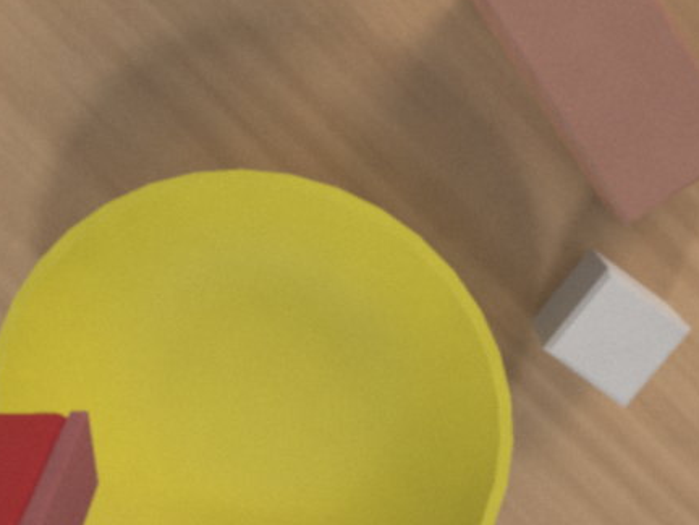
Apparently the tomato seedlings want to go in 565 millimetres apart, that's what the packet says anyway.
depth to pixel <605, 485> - 264 millimetres
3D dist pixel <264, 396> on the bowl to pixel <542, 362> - 74 millimetres
